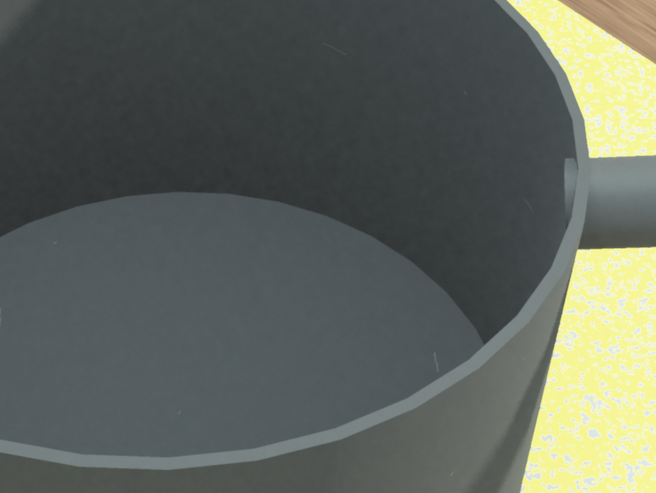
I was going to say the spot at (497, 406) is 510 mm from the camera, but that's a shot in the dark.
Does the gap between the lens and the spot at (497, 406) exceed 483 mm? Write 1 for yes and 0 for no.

0

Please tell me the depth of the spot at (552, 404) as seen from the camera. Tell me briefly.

Roughly 496 mm from the viewpoint.

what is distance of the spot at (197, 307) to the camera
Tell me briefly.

512 mm or so.

